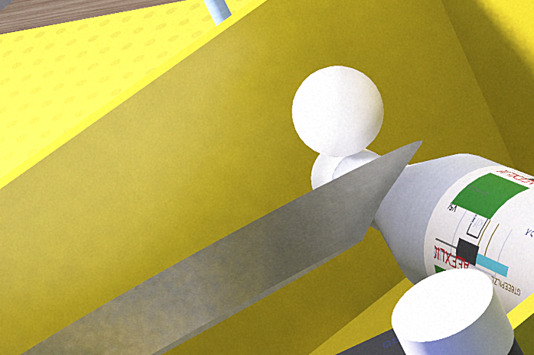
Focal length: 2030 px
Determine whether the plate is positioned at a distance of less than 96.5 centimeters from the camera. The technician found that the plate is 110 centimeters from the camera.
no

